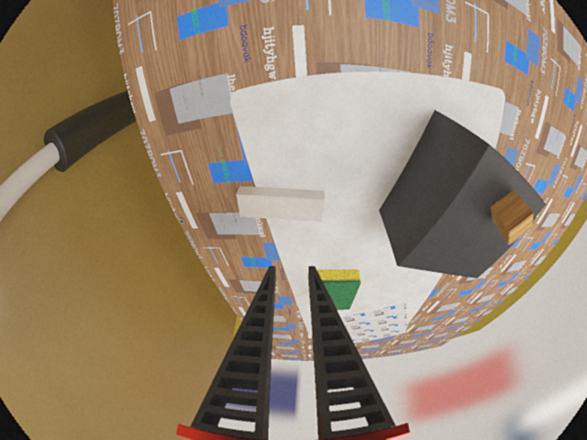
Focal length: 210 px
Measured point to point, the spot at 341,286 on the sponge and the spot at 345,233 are 11 centimeters apart.
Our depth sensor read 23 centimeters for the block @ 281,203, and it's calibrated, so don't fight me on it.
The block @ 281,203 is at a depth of 23 centimeters.
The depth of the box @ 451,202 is 13 centimeters.
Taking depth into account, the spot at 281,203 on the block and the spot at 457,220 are 18 centimeters apart.
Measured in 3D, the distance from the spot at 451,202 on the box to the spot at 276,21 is 20 centimeters.
